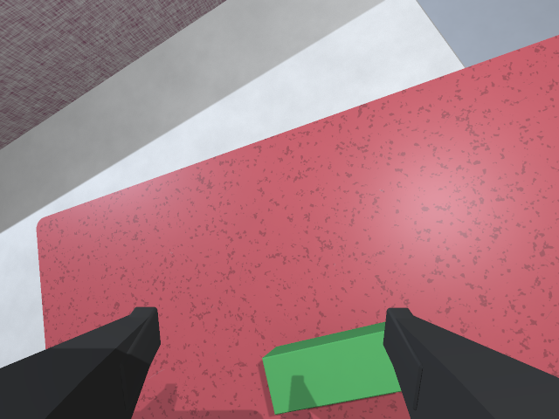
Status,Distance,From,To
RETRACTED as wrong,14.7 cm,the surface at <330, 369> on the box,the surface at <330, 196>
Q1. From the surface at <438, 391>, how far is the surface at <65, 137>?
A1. 47.2 cm.

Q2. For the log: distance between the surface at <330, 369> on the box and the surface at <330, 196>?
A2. 14.5 cm.

